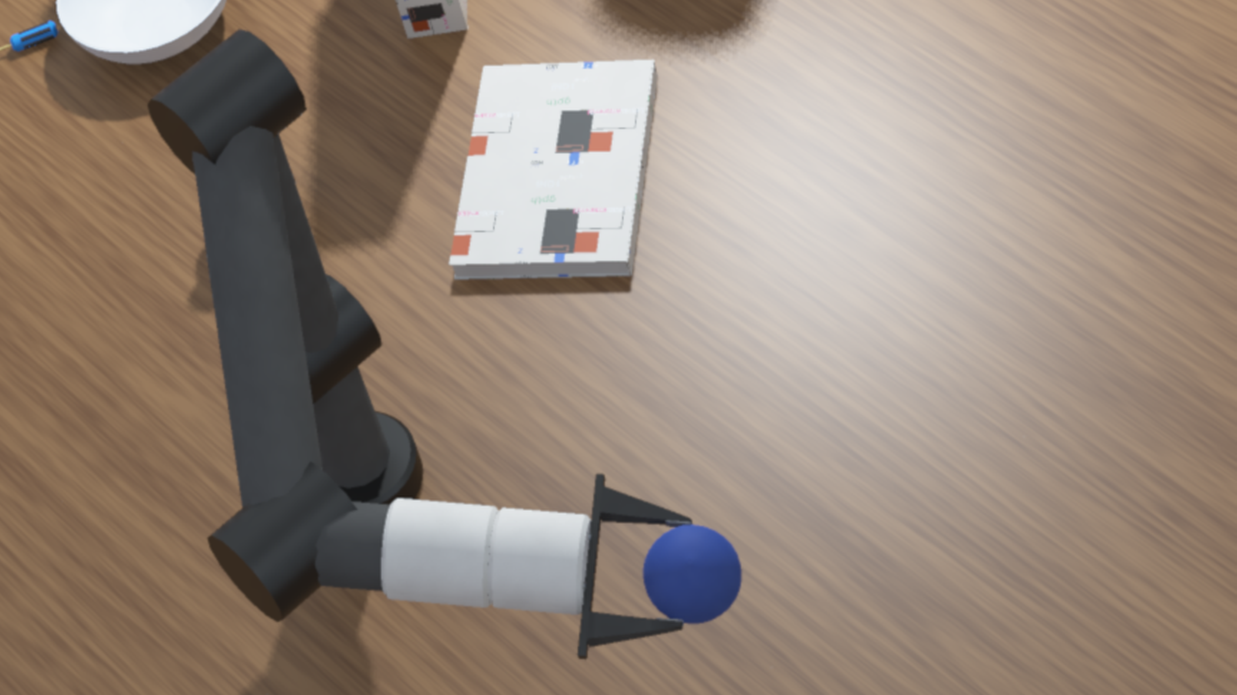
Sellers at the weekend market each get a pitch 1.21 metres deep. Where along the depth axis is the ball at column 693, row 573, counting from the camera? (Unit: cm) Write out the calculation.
True size ≈ 6.6 cm
Edge pixels: (657, 539), (728, 610)
Apparent size = √((728 - 657)² + (610 - 539)²) = 100 px
Focal length ≈ 3330 px
Distance from the camera = focal length × true size / apparent size = 3330 × 6.6 / 100 = 219.8 cm
